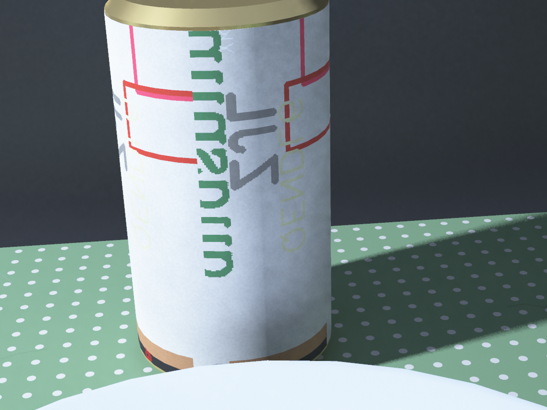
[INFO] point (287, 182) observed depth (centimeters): 27.5
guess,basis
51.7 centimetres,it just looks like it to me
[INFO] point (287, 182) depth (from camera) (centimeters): 27.5
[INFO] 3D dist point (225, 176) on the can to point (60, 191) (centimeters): 19.1
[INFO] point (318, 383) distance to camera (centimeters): 26.9
